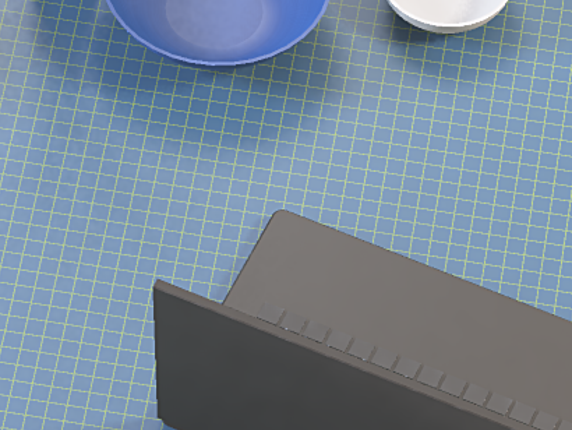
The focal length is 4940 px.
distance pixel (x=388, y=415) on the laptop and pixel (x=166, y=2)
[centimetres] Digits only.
55
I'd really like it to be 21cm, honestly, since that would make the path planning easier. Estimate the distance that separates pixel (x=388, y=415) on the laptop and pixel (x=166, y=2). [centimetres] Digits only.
55
